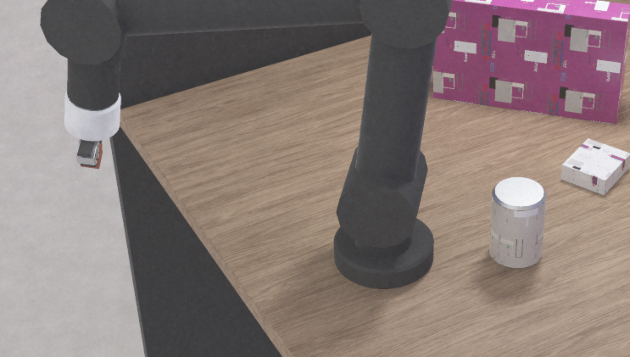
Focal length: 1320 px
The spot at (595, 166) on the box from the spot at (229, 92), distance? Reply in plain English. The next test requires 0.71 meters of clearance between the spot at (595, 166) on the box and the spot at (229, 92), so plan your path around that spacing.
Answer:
The straight-line distance between the spot at (595, 166) on the box and the spot at (229, 92) is 0.64 meters.
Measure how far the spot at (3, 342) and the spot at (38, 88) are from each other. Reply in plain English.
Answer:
Straight-line distance, the spot at (3, 342) to the spot at (38, 88): 1.12 meters.
